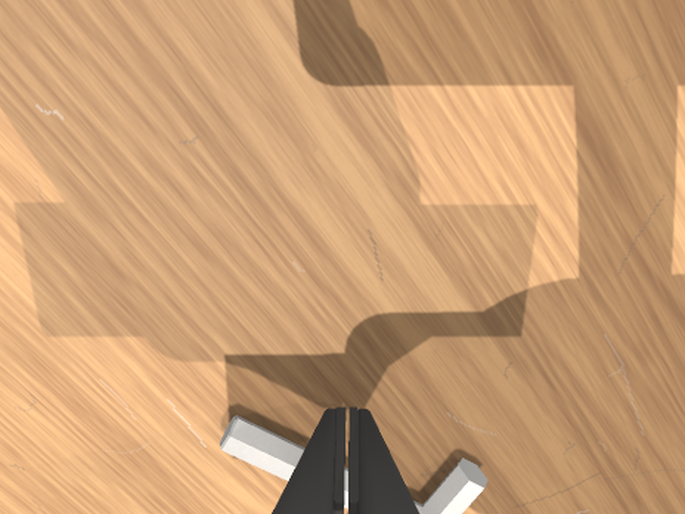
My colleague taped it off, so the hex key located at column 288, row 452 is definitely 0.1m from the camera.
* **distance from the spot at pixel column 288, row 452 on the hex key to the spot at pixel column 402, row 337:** 0.03m
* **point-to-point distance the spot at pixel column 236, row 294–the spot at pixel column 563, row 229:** 0.056m
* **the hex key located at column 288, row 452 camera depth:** 0.1m
